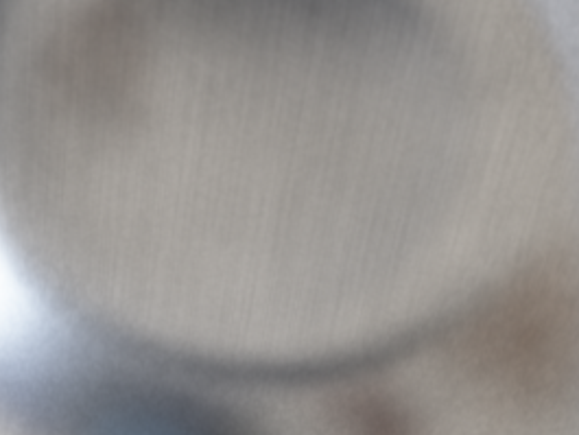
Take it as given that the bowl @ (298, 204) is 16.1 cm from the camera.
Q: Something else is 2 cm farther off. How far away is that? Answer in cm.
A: 18.1 cm.
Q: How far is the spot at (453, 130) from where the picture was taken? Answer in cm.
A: 15.4 cm.
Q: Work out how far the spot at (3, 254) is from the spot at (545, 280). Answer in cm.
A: 8.2 cm.
